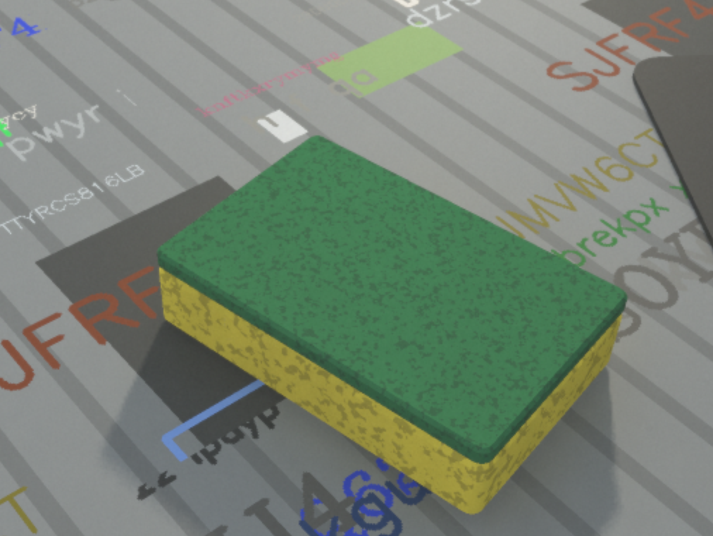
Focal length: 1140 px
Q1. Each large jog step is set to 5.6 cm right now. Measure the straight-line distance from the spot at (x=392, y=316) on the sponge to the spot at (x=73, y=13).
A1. 22.7 cm

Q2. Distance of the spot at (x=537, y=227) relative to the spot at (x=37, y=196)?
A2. 16.3 cm

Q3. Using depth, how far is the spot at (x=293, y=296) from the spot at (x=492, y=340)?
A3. 5.4 cm

